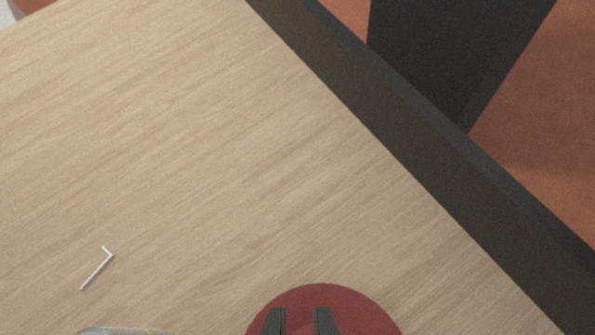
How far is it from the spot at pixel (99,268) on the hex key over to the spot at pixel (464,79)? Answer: 100.8 cm
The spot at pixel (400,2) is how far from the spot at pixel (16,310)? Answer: 113.6 cm
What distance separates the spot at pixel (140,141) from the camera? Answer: 55.9 cm
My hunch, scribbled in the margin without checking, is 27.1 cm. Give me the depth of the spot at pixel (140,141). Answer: 55.9 cm
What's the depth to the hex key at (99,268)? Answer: 47.6 cm
